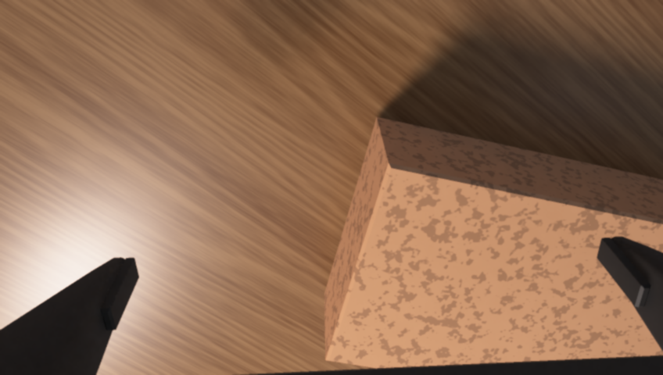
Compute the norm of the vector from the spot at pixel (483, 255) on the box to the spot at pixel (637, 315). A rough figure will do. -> 2 in
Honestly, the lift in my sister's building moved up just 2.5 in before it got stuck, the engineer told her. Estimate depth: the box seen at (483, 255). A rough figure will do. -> 5 in
